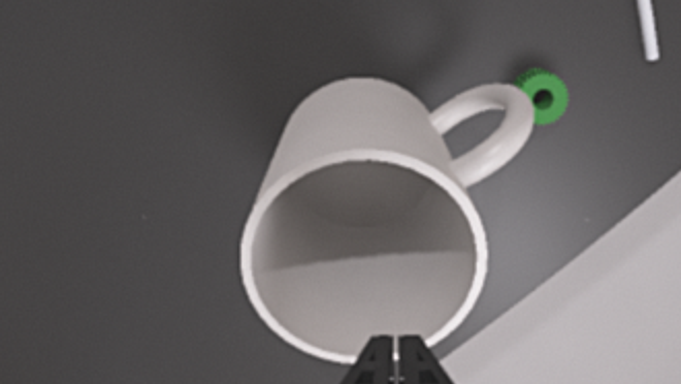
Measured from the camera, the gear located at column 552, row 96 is 25 cm away.
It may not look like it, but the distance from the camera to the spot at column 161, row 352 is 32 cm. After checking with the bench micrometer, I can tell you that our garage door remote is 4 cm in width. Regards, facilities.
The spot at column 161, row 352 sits 32 cm from the camera.
